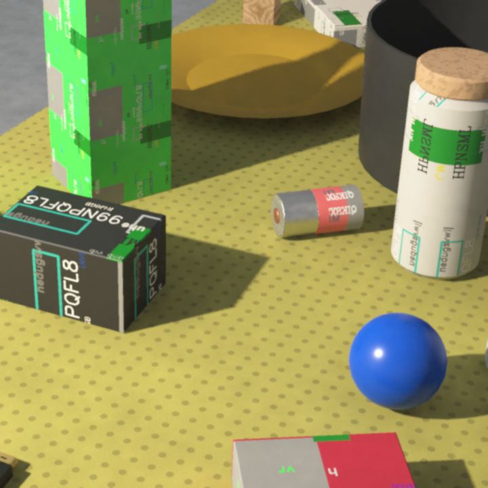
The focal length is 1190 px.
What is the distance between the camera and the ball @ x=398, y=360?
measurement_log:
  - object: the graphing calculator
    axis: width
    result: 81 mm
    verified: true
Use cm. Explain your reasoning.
Real span ≈ 5.5 cm
Opposite edges: (349, 361), (446, 361)
Span in the image = 446 - 349 = 97 px
Depth = focal length · real span / span in the image = 1190 · 5.5 / 97 = 67.5 cm
